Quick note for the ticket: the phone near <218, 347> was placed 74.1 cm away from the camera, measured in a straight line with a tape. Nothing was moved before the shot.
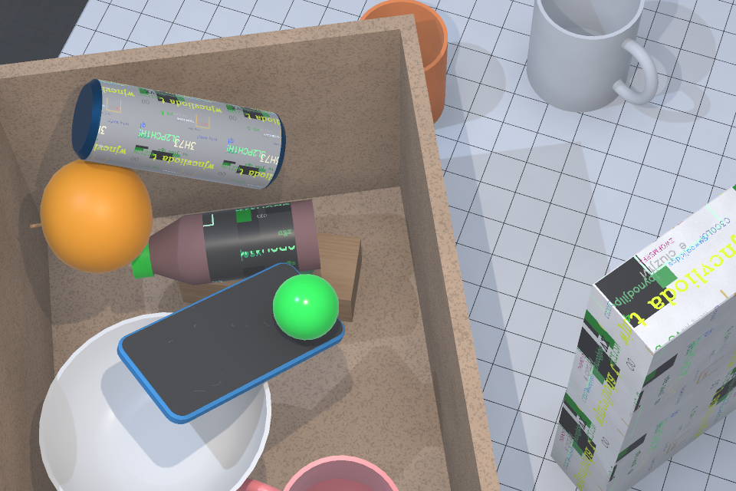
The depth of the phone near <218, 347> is 74.1 cm.
